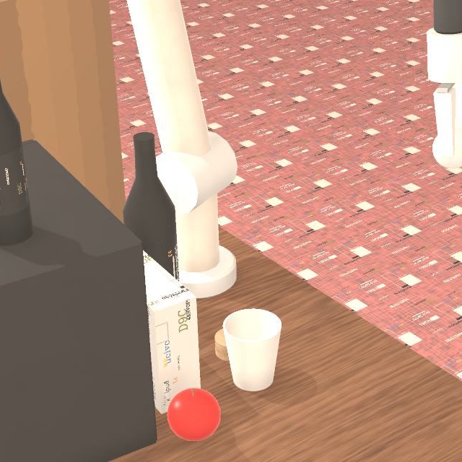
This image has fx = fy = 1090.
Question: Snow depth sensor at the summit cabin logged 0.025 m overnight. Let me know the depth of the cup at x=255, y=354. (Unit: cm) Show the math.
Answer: Real span: about 6.7 cm
Edge pixels: (227, 350), (277, 350)
Apparent span = 277 - 227 = 50 px
Distance = focal length * real span / apparent span = 1090 * 6.7 / 50 = 146.1 cm
